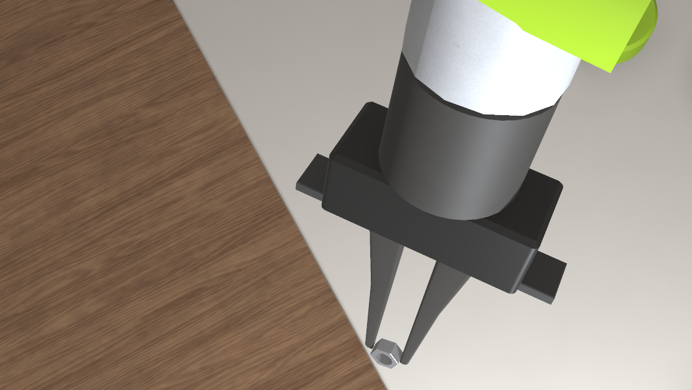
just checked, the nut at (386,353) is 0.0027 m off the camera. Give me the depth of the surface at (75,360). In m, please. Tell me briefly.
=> Estimated at 1.437 m.
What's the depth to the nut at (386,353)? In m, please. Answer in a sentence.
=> I think there's been a mix-up: it looks like 0.475 m, not 0.0027 m.
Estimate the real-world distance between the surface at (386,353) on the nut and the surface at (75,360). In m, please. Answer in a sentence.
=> It's about 1.104 m.
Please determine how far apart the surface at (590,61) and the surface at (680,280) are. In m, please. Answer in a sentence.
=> It's about 0.641 m.
